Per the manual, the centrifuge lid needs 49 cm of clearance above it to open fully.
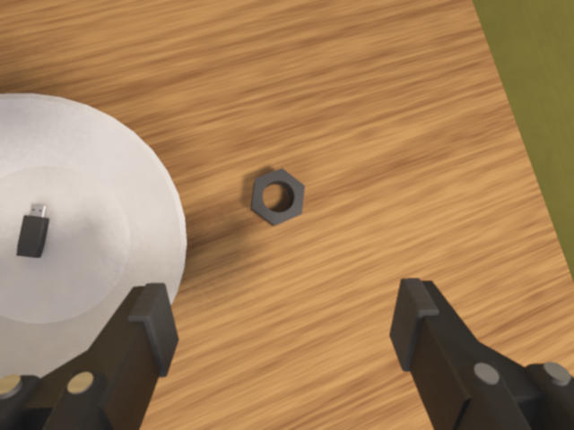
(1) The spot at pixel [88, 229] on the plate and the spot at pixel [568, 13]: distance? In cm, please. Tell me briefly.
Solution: Straight line: 65.1 cm.
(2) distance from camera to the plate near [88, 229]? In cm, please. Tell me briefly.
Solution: I'd estimate 19.4 cm.
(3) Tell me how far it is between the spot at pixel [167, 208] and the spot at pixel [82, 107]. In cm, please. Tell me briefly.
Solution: Looks like 7.2 cm.
